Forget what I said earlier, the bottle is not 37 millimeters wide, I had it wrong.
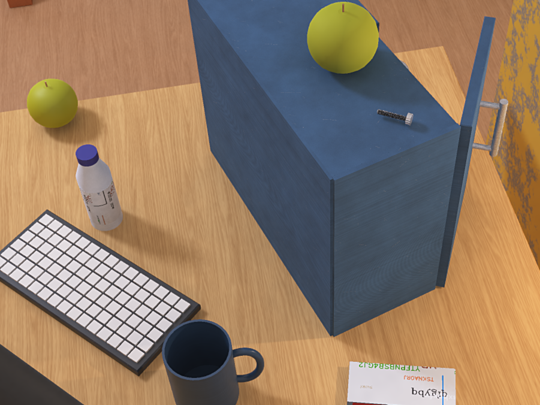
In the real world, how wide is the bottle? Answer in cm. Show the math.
Distance from the camera ≈ 129.7 cm
Edges: (81, 192), (112, 182)
Span in pixels = √((112 - 81)² + (192 - 182)²) = 33 px
Focal length ≈ 910 px
Actual span = distance from the camera × span in pixels / focal length = 129.7 × 33 / 910 = 4.7 cm
